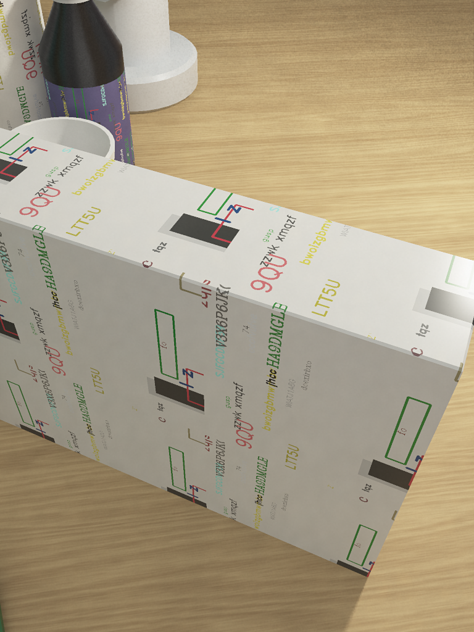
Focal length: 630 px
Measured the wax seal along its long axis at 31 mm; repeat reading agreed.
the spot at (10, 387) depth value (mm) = 323
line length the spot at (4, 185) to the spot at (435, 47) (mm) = 630
